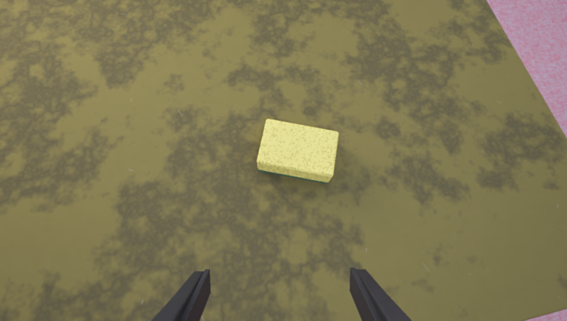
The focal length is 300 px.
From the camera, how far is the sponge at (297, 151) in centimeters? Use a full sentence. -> In camera coordinates, the sponge at (297, 151) has a depth of 40.1 cm.
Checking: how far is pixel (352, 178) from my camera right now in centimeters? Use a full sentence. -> Measured from the camera, pixel (352, 178) is 43.1 cm away.
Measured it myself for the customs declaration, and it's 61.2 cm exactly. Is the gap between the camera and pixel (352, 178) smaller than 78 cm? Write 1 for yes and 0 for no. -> 1
